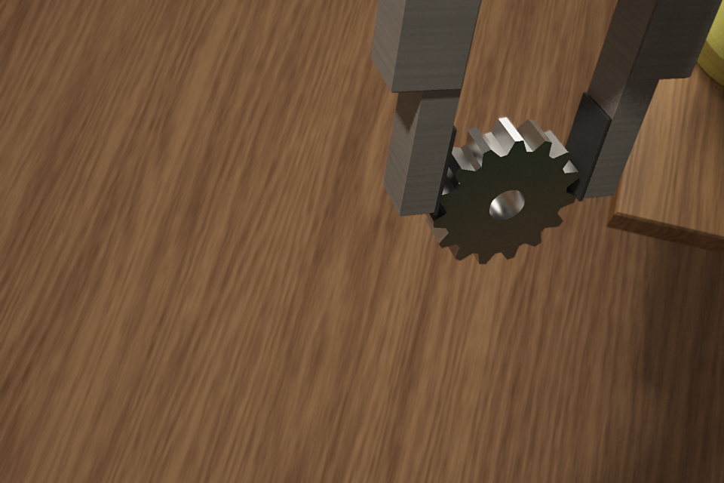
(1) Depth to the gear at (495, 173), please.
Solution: 289 millimetres
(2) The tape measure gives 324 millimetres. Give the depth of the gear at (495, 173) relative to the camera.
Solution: 324 millimetres
